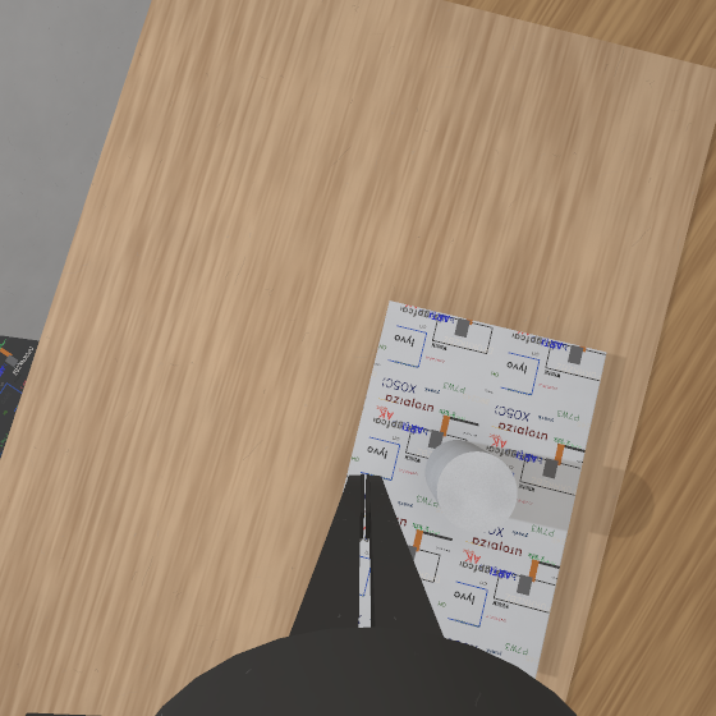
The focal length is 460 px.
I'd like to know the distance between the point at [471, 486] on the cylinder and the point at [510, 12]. Approximately 35.1 centimetres.
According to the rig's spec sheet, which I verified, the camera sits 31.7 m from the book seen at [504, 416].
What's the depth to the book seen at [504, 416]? That 31.7 m doesn't fit this picture. I'd estimate 31.7 centimetres.
